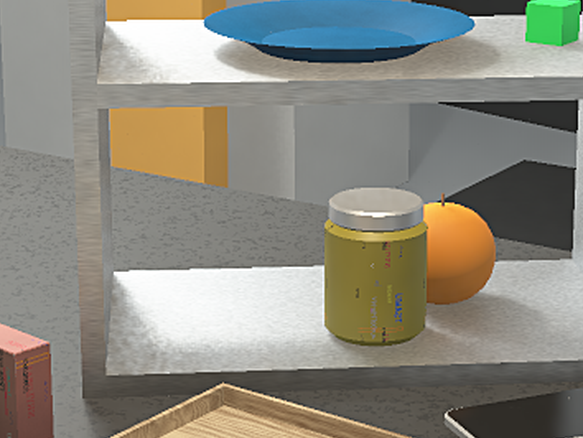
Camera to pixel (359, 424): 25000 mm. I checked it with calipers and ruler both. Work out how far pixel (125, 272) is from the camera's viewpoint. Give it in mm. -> Roughly 1481 mm
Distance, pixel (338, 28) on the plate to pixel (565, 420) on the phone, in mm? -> Roughly 358 mm
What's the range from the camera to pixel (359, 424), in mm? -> It looks closer to 1181 mm, so I'd double-check that 25000 mm.
